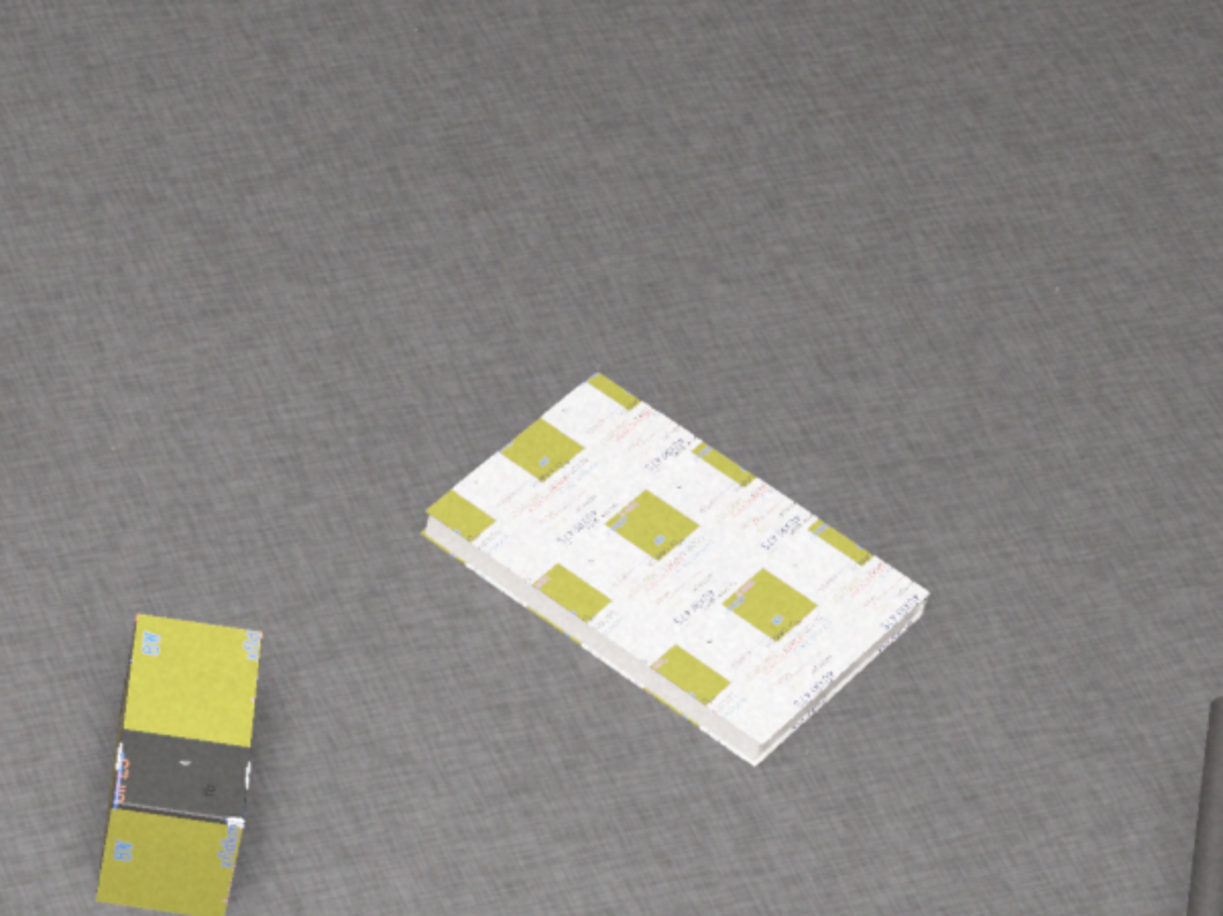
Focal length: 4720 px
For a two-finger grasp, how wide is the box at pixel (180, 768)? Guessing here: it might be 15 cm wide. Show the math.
Distance from the camera ≈ 230.5 cm
Opposite edges: (115, 758), (247, 775)
Size in pixels = √((247 − 115)² + (775 − 758)²) = 133 px
Actual size = distance from the camera × size in pixels ÷ focal length = 230.5 × 133 ÷ 4720 = 6.5 cm
